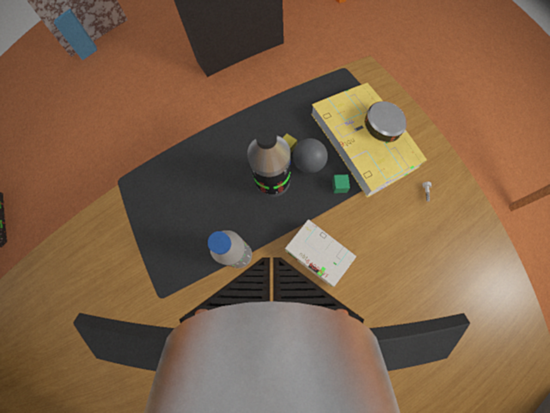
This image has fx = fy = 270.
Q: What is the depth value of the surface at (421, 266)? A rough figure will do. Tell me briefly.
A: It's 0.48 m away.
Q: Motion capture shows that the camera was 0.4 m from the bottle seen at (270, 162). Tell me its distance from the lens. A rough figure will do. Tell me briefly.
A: That's given as 0.4 m.
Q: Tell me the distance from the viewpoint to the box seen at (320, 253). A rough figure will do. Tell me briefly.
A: The camera is 0.46 m from the box seen at (320, 253).
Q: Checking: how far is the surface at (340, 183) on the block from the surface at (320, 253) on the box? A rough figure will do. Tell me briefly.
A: 0.14 m
